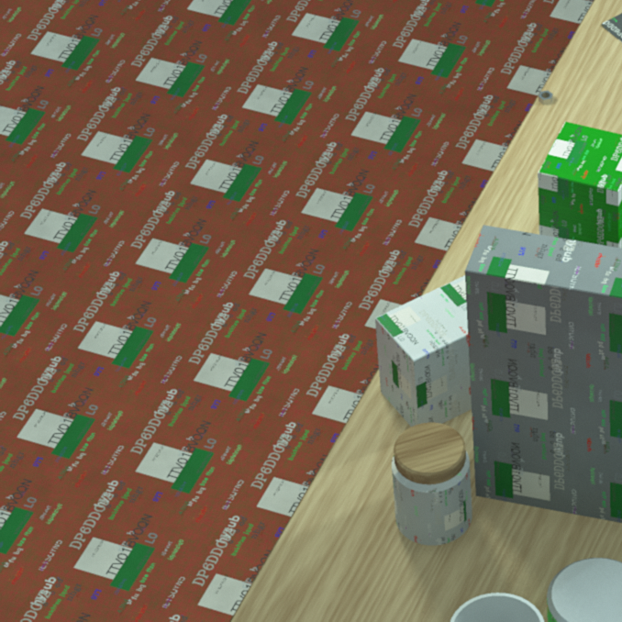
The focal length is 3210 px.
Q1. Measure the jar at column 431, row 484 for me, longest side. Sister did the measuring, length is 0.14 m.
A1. 0.14 m

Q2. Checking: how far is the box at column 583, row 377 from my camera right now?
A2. 3.5 m

